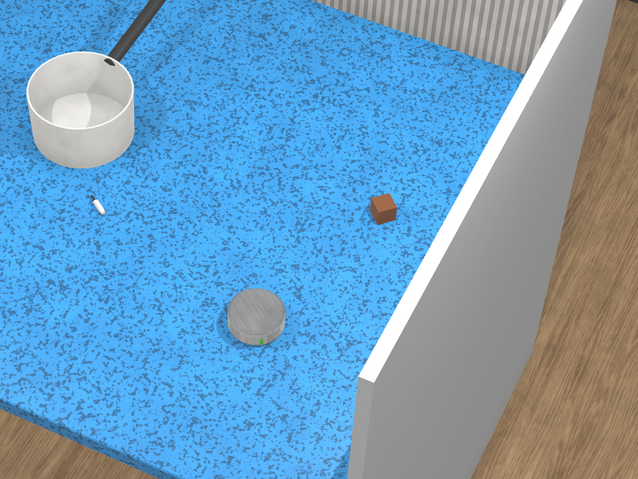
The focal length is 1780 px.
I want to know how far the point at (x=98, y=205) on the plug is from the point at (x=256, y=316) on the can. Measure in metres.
approx. 0.34 metres
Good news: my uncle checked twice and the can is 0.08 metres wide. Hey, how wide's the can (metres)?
0.08 metres
